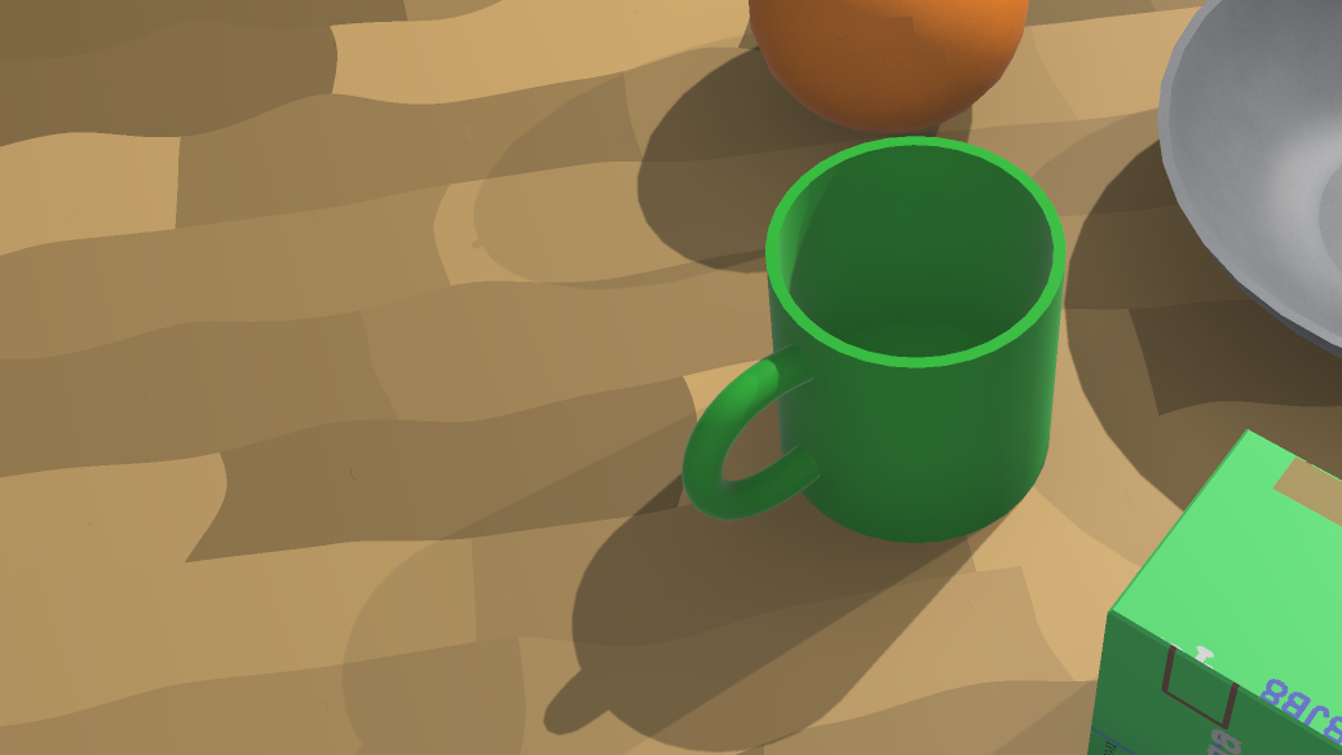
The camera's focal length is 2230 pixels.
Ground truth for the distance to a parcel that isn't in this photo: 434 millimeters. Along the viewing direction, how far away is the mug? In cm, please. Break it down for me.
Physical span ≈ 10.2 cm
Endpoints: (856, 530), (905, 137)
Span in the image = √((905 − 856)² + (530 − 137)²) = 396 px
Depth = focal length × physical span ÷ span in the image = 2230 × 10.2 ÷ 396 = 57.4 cm
